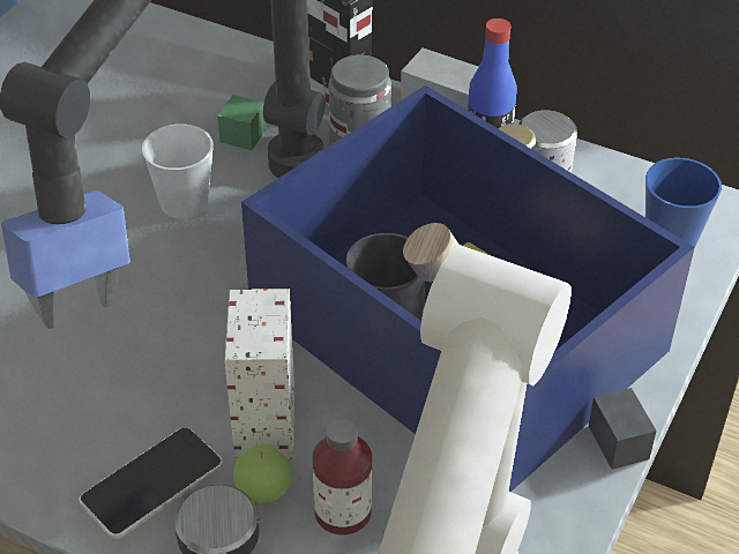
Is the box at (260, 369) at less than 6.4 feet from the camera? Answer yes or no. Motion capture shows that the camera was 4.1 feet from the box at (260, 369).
yes
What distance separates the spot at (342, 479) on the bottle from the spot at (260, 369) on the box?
0.4 feet
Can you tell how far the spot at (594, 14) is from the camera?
5.8 feet
